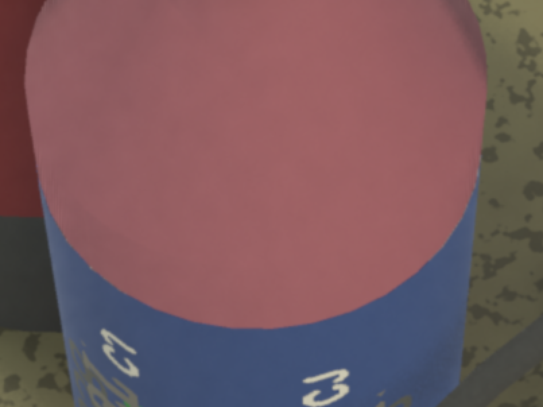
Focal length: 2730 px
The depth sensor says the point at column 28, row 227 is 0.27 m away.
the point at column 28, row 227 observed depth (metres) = 0.27
